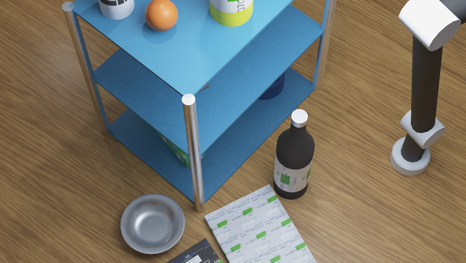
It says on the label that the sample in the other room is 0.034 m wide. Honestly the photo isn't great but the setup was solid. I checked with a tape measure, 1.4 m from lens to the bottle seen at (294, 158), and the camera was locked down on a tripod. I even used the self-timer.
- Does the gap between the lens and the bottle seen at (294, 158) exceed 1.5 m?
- No.
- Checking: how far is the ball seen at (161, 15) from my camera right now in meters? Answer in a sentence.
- The camera is 1.2 m from the ball seen at (161, 15).
